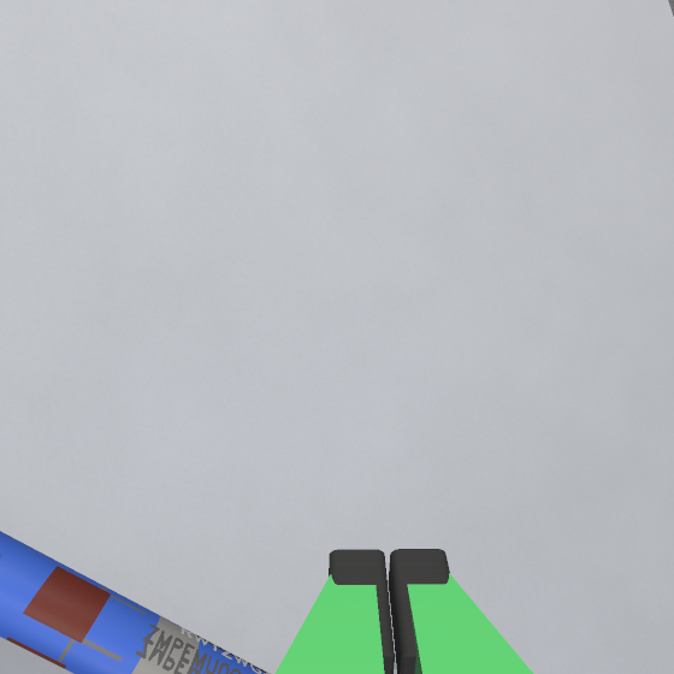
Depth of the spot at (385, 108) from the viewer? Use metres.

0.133m

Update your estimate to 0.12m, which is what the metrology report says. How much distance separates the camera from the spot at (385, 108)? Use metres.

0.12m

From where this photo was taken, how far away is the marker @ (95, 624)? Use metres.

0.087m

